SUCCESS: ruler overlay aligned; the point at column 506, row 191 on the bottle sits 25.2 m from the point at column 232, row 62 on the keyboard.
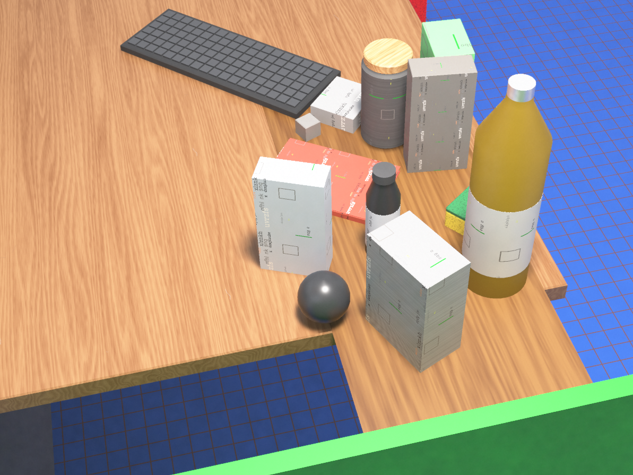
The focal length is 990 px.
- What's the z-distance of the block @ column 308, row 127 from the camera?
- Around 58.4 inches.
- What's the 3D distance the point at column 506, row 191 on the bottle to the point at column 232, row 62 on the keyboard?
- It looks closer to 25.2 inches, so I'd double-check that 25.2 m.
